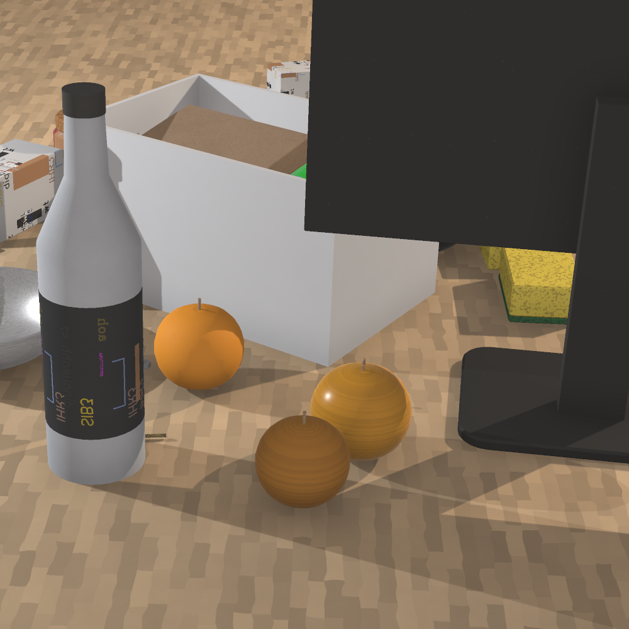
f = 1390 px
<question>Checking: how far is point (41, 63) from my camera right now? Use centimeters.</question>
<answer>208.2</answer>
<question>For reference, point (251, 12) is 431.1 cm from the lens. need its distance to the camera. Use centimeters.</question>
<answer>431.1</answer>
